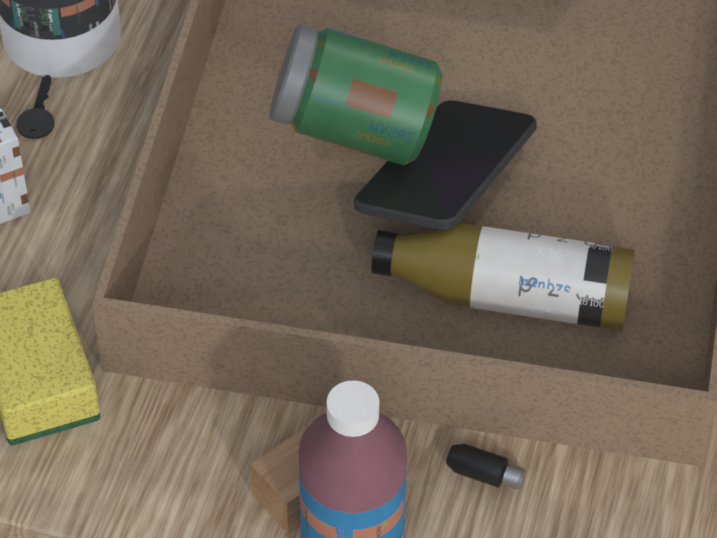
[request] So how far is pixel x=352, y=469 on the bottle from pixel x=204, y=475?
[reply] 0.18 m
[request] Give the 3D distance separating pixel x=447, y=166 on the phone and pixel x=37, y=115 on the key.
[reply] 0.31 m
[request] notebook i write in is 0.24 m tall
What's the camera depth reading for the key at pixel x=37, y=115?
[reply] 1.69 m
